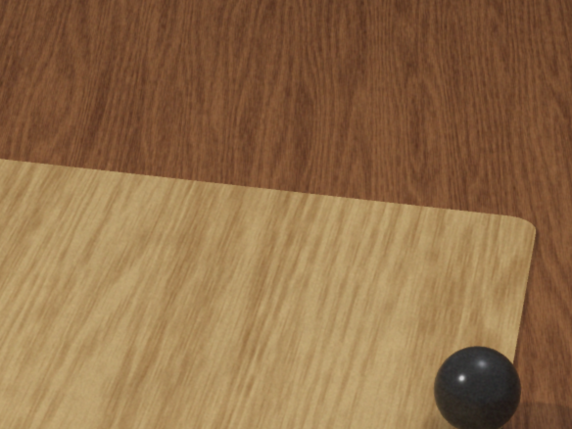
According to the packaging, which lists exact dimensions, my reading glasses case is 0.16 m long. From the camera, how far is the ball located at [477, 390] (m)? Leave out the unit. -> 1.29
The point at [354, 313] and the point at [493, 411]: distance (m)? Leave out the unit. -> 0.14
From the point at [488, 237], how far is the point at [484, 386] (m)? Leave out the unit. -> 0.22
